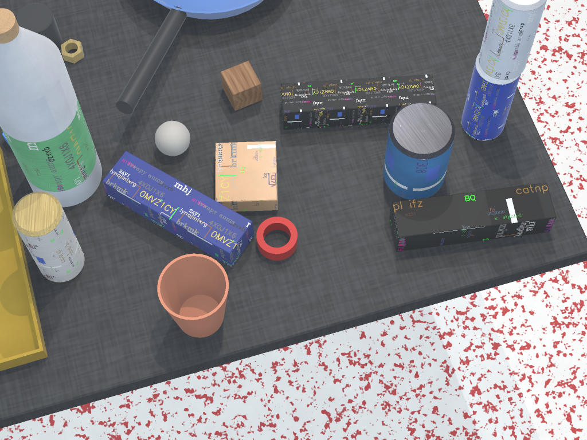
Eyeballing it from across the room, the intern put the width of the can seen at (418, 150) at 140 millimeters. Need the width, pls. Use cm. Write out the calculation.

Distance from the camera ≈ 121.0 cm
Opposite edges: (386, 144), (449, 157)
Apparent size = √((449 − 386)² + (157 − 144)²) = 64 px
Focal length ≈ 1070 px
True size = distance from the camera × apparent size / focal length = 121.0 × 64 / 1070 = 7.2 cm
